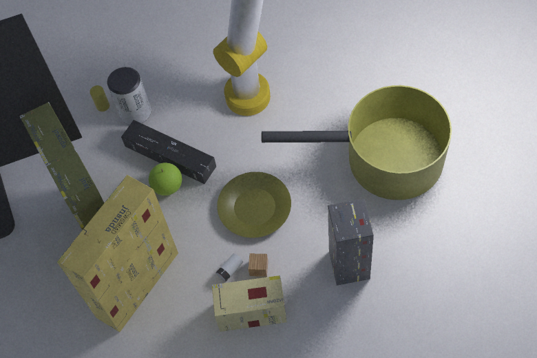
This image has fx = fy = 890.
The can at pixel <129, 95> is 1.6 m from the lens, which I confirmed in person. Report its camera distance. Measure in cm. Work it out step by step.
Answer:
Depth = 160.0 cm, as given
No estimate is needed, so the answer is 160.0 cm.
